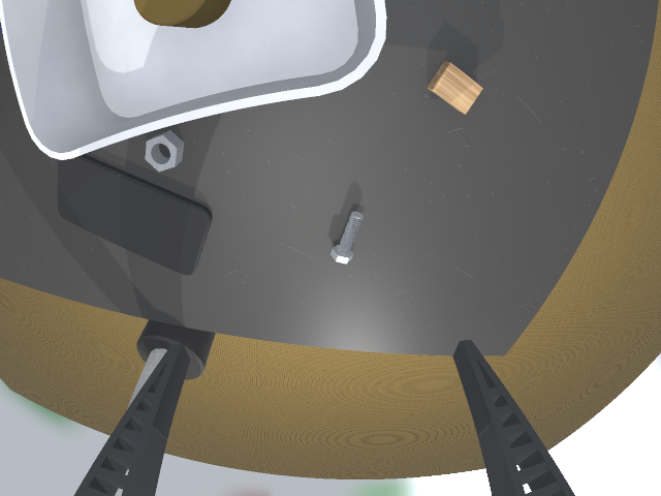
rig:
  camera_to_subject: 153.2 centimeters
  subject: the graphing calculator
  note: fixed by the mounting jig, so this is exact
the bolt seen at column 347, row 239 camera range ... 24.6 centimeters
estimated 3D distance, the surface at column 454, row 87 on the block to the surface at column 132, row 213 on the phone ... 26.5 centimeters
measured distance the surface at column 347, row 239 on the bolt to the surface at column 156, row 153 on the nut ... 16.1 centimeters
